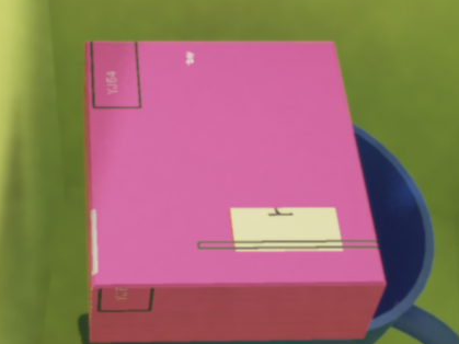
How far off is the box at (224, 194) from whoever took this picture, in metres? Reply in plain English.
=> Roughly 0.316 metres from the viewpoint.
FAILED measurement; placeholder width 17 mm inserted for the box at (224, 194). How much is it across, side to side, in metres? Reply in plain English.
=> Something like 0.078 metres.
